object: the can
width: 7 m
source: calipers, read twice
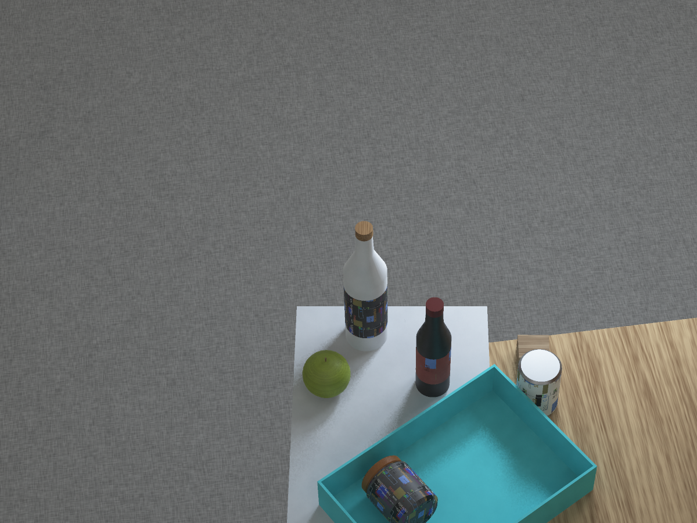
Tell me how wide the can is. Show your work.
7 m can't be right, so I'll go by the picture.
Depth ≈ 286.3 cm
Opposite edges: (517, 378), (559, 384)
Size in the image = √((559 − 517)² + (384 − 378)²) = 42 px
Focal length ≈ 1690 px
Real size = depth × size in the image ÷ focal length = 286.3 × 42 ÷ 1690 = 7.1 cm
